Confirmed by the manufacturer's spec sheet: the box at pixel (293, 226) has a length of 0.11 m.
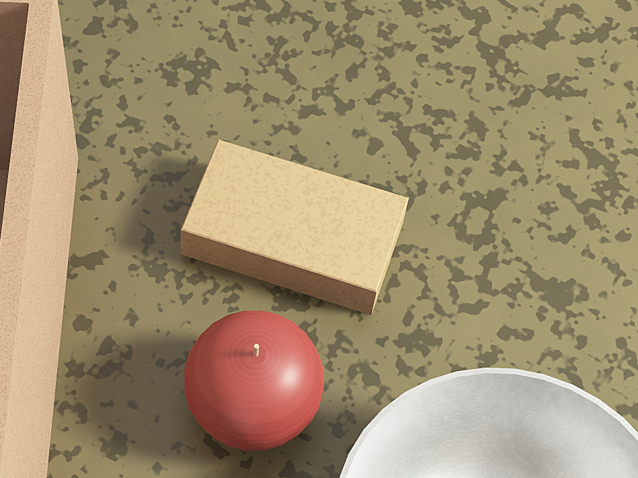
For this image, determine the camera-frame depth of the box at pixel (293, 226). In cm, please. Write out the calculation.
True span = 11.0 cm (as stated)
Edge pixels: (195, 194), (391, 257)
Span in pixels = sqrt((391 - 195)^2 + (257 - 194)^2) = 206 px
Focal length: about 1620 px
Depth = focal length * true span / span in pixels = 1620 * 11.0 / 206 = 86.5 cm
